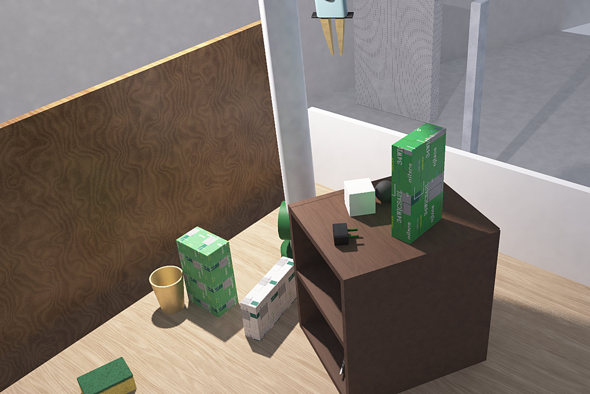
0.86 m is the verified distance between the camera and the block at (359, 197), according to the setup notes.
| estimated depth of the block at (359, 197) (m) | 0.86 |
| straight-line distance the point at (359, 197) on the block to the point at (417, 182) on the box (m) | 0.105 |
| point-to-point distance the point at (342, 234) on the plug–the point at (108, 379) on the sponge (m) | 0.401 |
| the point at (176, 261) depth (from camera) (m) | 1.232 |
